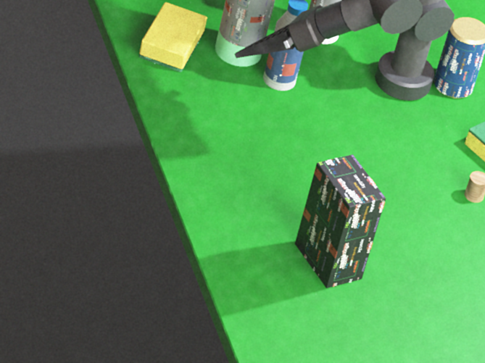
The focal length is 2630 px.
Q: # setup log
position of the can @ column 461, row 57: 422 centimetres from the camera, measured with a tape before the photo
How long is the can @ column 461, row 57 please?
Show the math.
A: Depth = 422.0 cm (from the question)
Endpoints: (449, 96), (473, 18)
Size in the image = sqrt((473 - 449)**2 + (96 - 18)**2) = 82 px
Actual size = depth * size in the image / focal length = 422.0 * 82 / 2630 = 13.2 cm
